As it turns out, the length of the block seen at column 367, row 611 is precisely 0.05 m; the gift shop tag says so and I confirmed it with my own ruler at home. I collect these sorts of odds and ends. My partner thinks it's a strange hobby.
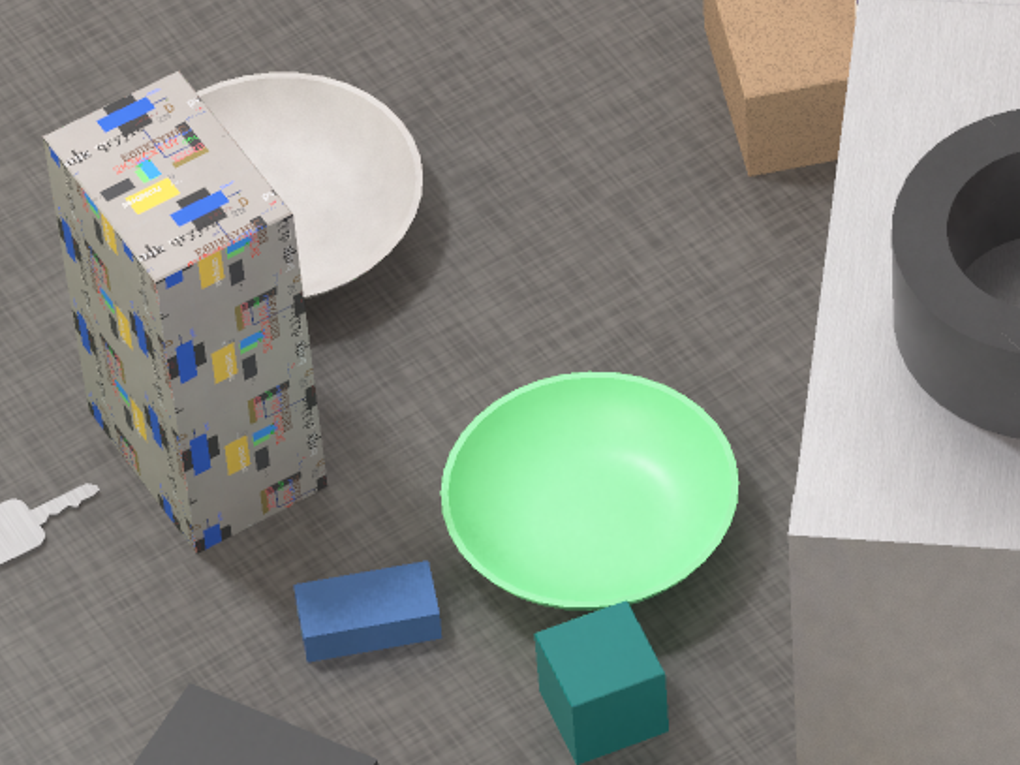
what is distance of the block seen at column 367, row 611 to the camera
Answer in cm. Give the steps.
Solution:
True size = 5.0 cm (from the question)
Edge pixels: (299, 623), (434, 599)
Size in the image = √((434 − 299)² + (623 − 599)²) = 137 px
Focal length ≈ 6440 px
Depth = focal length × true size ÷ size in the image = 6440 × 5.0 ÷ 137 = 235.0 cm
